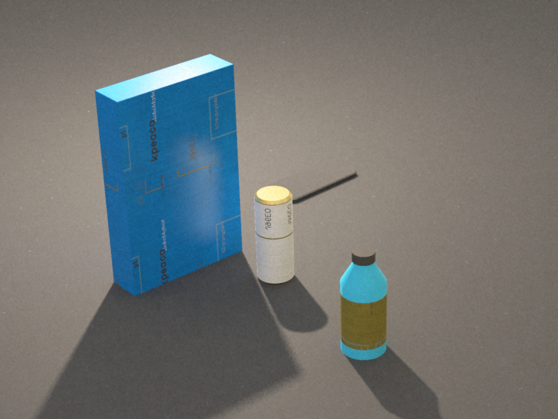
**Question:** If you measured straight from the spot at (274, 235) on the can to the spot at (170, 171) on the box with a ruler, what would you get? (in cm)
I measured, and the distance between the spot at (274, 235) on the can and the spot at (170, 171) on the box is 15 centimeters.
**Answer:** 15 centimeters.

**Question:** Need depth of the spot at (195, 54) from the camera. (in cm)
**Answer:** 241 centimeters.

